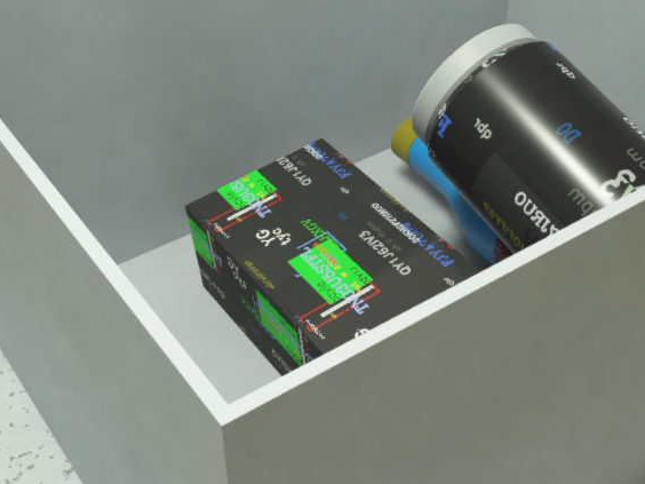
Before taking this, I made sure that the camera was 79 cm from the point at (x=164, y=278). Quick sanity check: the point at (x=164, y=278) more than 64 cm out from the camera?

Yes.

